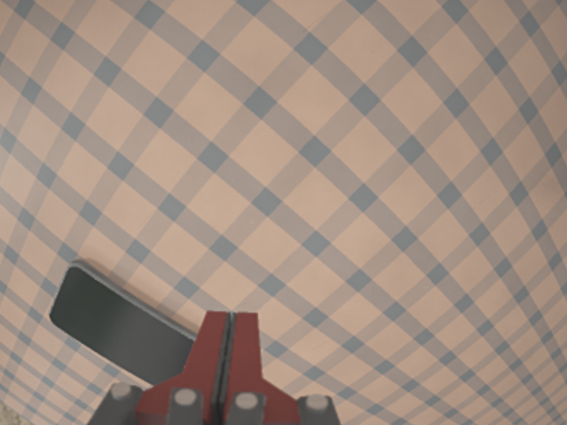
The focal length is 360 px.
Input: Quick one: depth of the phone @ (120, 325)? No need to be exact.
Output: 24 centimeters
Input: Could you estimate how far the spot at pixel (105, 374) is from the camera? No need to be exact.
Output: 27 centimeters
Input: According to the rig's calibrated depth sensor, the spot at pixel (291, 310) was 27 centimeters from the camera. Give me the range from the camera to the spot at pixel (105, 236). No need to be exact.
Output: 24 centimeters
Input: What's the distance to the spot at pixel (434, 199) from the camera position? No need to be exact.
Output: 24 centimeters
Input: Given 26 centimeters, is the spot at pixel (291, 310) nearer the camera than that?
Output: no
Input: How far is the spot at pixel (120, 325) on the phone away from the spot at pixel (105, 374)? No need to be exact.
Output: 9 centimeters
